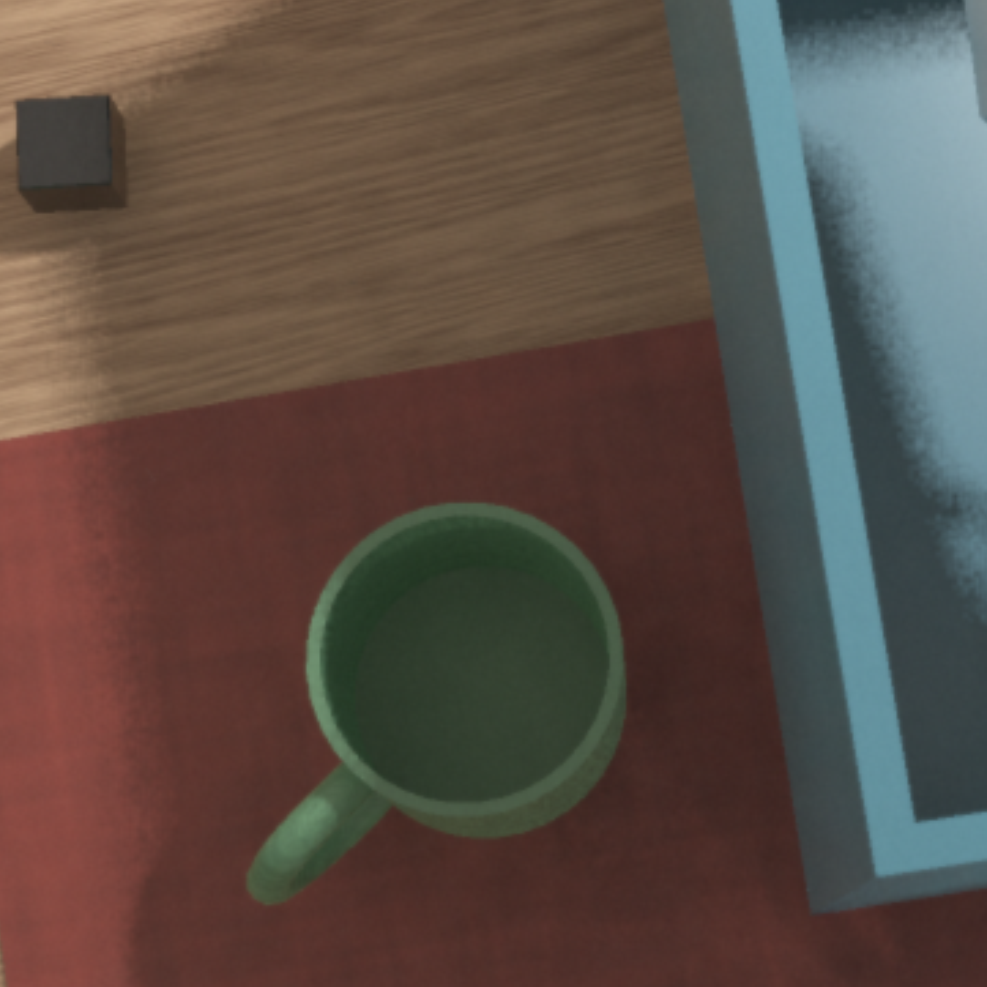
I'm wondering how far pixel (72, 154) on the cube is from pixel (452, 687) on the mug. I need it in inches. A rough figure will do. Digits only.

6

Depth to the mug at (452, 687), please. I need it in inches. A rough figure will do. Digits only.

29

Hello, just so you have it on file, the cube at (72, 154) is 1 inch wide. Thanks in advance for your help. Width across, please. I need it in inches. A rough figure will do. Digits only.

1

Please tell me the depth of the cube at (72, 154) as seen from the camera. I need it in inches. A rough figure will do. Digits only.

29

